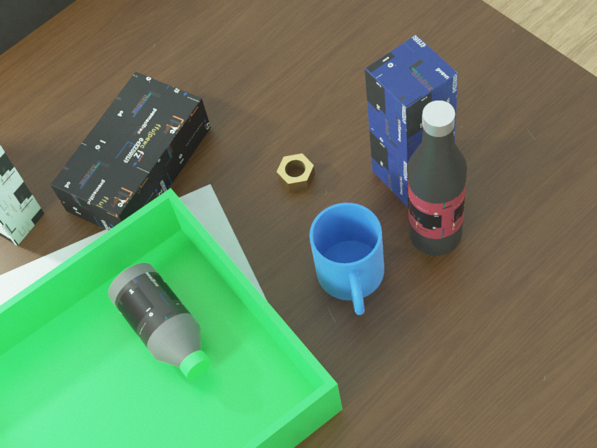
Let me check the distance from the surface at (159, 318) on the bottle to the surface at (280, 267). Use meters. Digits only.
0.16
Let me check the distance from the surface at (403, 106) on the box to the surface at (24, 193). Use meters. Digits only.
0.46
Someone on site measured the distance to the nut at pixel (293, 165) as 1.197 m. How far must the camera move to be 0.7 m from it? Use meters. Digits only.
0.497
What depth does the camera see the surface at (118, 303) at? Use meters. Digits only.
1.087
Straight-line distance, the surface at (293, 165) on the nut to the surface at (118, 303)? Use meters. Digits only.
0.269
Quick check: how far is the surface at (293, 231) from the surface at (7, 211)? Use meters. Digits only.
0.329
